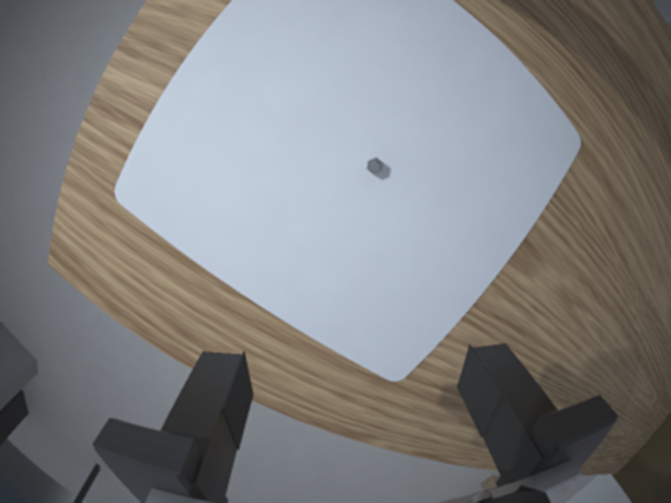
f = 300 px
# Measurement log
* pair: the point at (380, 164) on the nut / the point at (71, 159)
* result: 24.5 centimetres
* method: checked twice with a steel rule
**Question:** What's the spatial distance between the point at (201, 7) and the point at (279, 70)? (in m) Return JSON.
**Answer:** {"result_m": 0.084}

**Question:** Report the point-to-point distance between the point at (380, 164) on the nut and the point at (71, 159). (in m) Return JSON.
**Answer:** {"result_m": 0.245}

